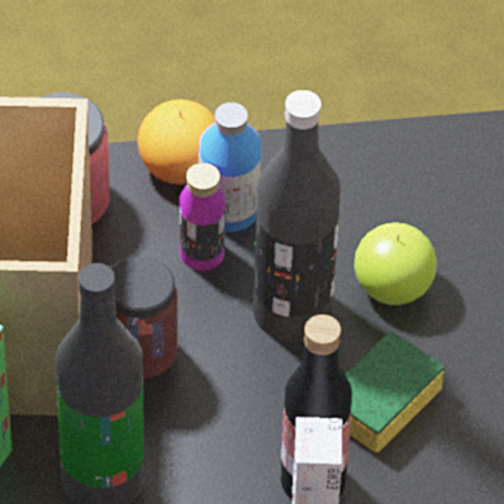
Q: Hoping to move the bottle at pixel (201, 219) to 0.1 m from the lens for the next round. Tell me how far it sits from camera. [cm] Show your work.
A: Actual span ≈ 4.2 cm
Edges: (180, 216), (224, 216)
Apparent span = 224 - 180 = 44 px
Focal length ≈ 3130 px
Distance = focal length * actual span / apparent span = 3130 * 4.2 / 44 = 298.8 cm
